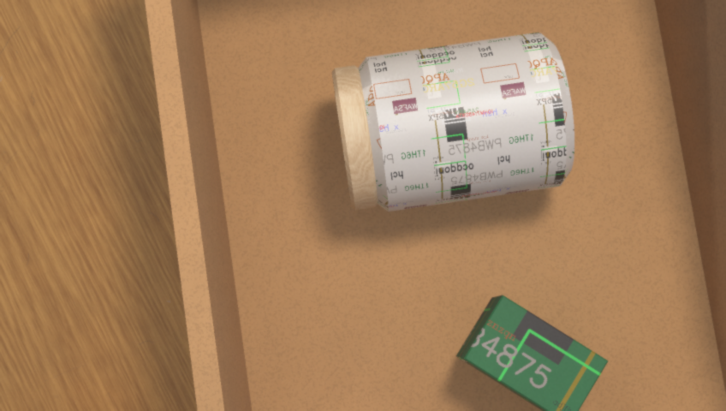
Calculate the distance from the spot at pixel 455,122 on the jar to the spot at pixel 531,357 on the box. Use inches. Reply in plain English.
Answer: Going straight from the spot at pixel 455,122 on the jar to the spot at pixel 531,357 on the box covers 5.2 inches.
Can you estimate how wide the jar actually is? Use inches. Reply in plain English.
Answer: The width across the jar works out to 3.3 inches.
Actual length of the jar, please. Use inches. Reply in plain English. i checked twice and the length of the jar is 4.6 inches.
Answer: The longest visible dimension of the jar is 4.6 inches.
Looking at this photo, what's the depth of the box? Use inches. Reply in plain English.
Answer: The camera sees the box at a depth of 22.4 inches.
